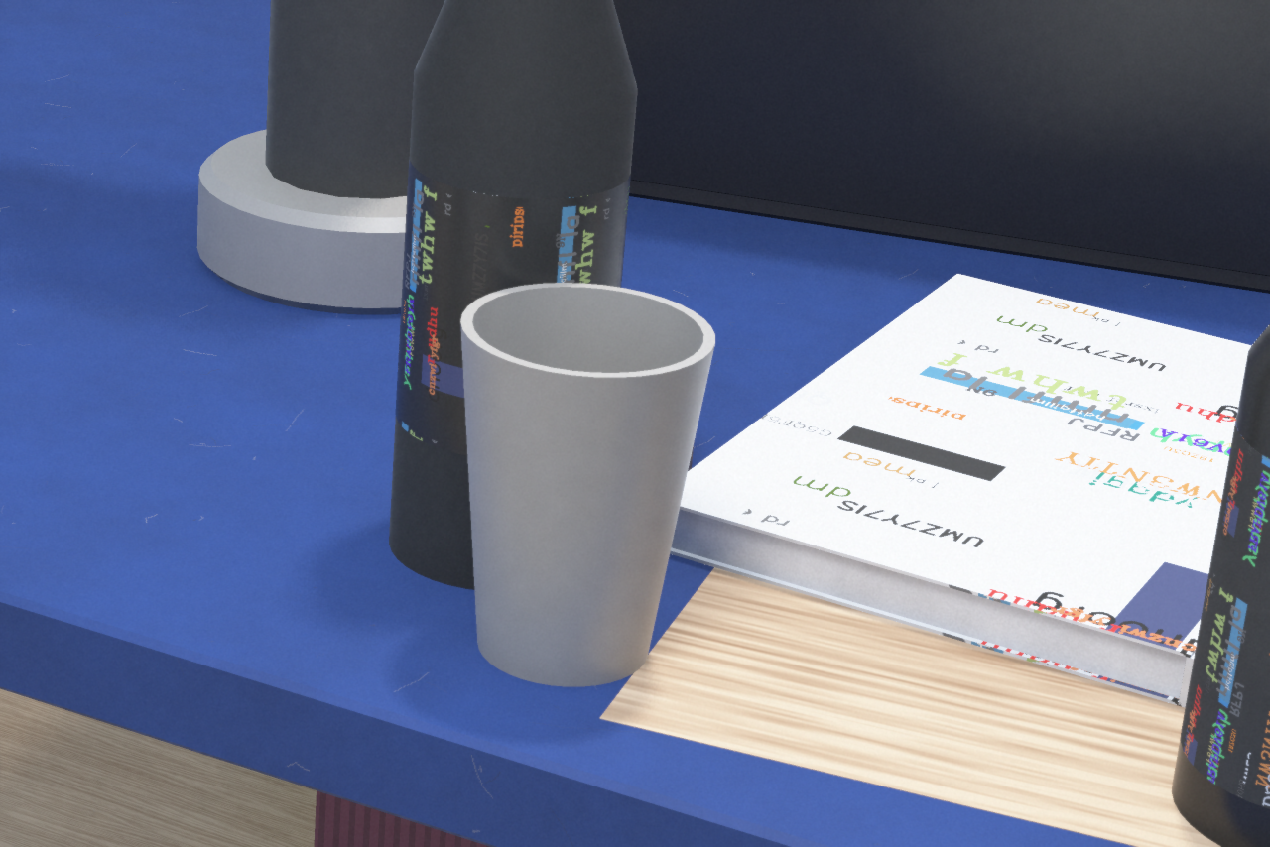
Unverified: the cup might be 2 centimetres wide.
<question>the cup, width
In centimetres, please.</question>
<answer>Probably around 6 centimetres.</answer>
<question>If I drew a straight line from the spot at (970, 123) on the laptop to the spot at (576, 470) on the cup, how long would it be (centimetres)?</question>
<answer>I'd say 39 centimetres.</answer>
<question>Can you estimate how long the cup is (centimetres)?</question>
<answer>Around 11 centimetres long.</answer>
